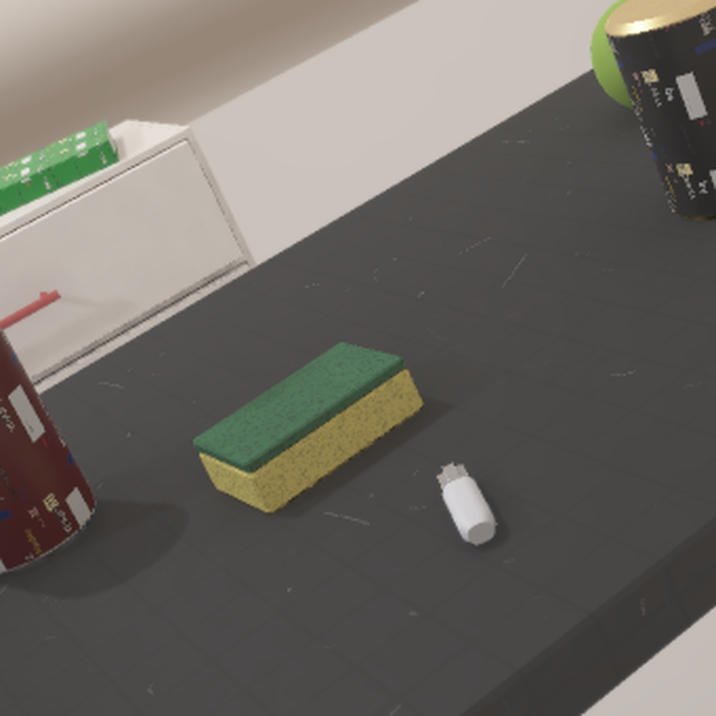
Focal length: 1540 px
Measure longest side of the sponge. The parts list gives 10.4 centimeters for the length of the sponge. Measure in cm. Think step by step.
Actual size ≈ 10.4 cm (from the question)
No estimate is needed, so the answer is 10.4 cm.
